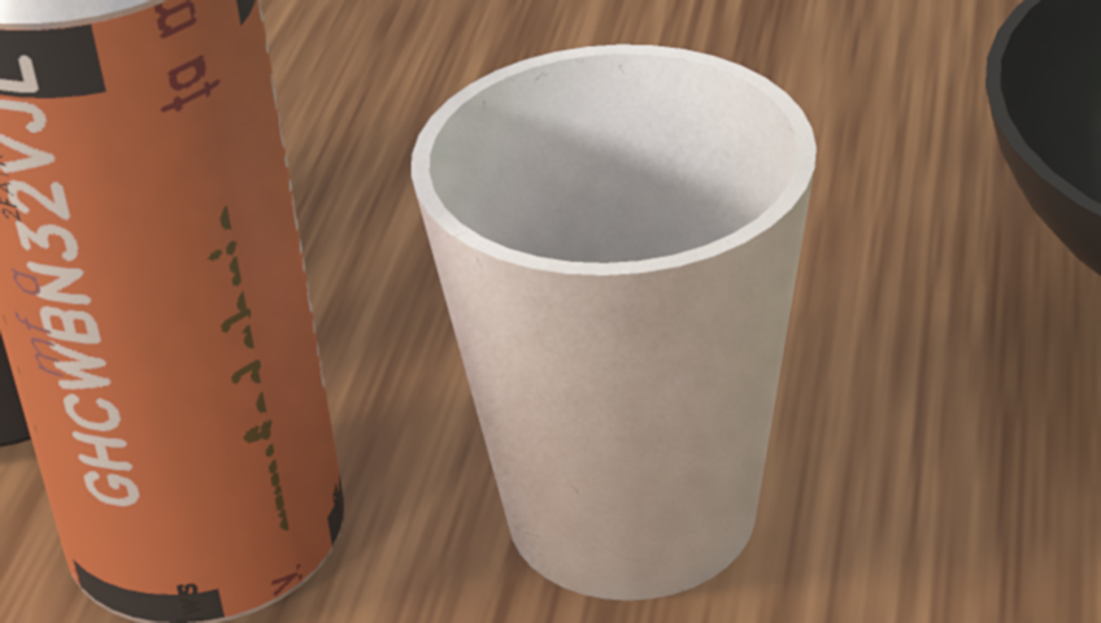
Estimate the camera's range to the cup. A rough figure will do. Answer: 14 inches
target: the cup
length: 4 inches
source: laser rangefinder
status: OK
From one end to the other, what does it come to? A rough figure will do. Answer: 4 inches
